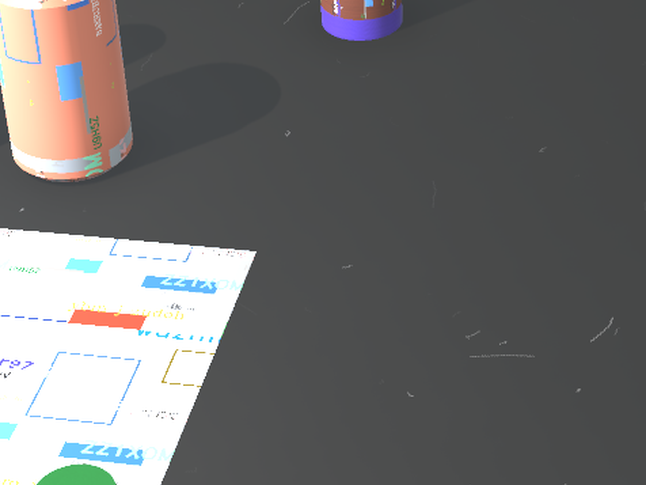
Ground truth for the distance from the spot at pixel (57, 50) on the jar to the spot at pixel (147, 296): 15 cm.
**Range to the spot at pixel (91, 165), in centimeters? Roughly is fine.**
About 108 cm

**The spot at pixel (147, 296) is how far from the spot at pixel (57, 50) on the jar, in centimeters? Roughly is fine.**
15 cm

